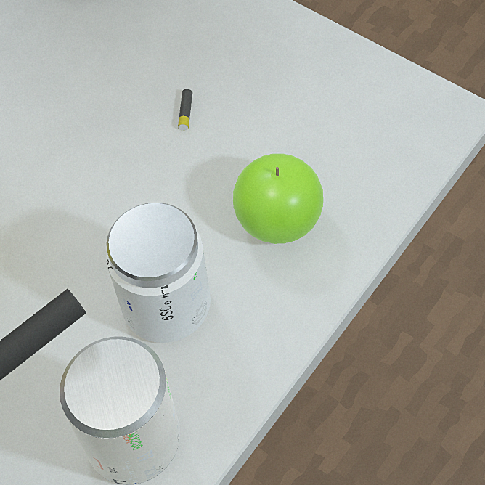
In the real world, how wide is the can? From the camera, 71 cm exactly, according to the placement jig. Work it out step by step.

Distance = 71.0 cm, as given
Opposite edges: (75, 434), (169, 386)
Apparent span = √((169 - 75)² + (434 - 386)²) = 106 px
Focal length ≈ 980 px
Physical span = distance · apparent span / focal length = 71.0 · 106 / 980 = 7.7 cm
